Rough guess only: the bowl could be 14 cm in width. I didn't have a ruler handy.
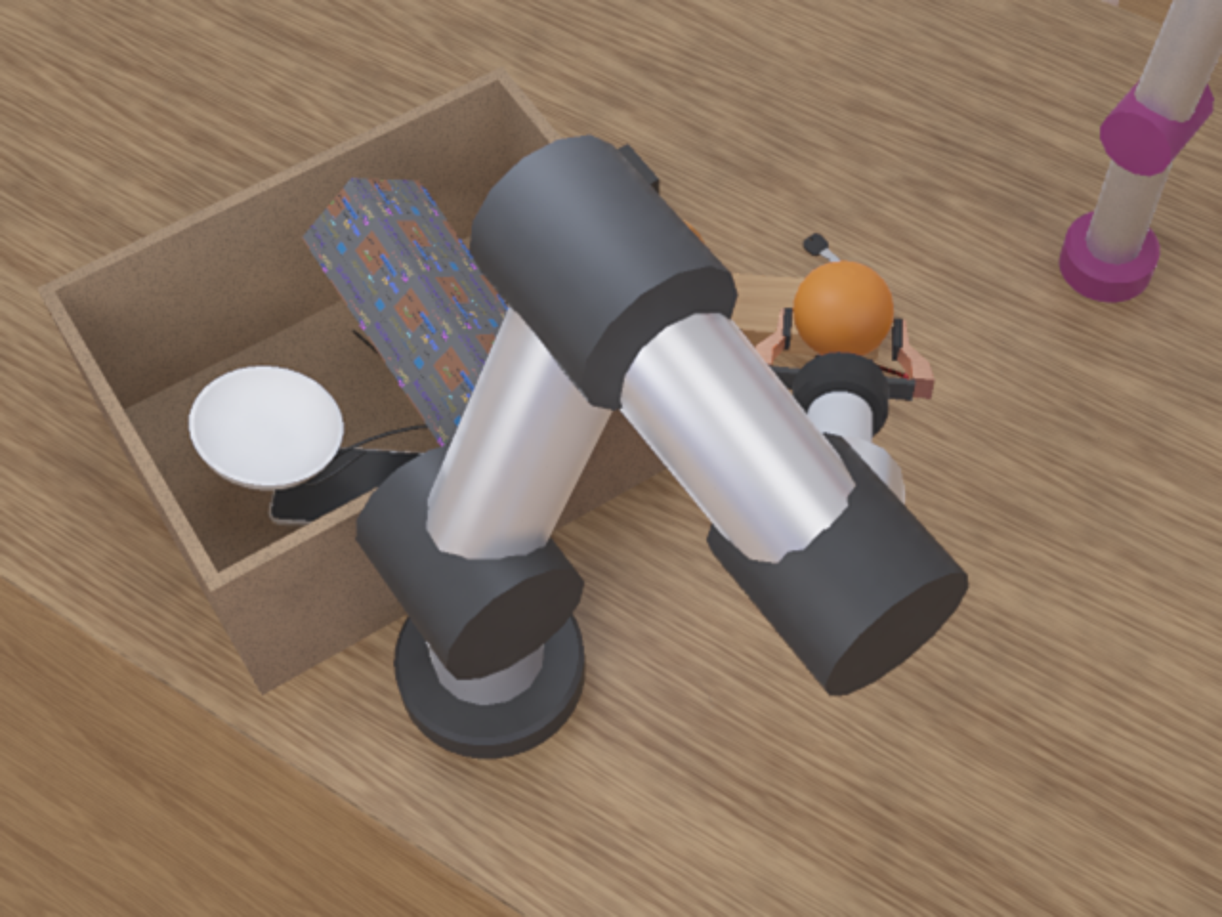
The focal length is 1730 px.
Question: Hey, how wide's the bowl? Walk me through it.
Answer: Distance ~ 130.8 cm
Edges: (191, 427), (340, 427)
Size in pixels = 340 - 191 = 149 px
Real size = distance * size in pixels / focal length = 130.8 * 149 / 1730 = 11.3 cm
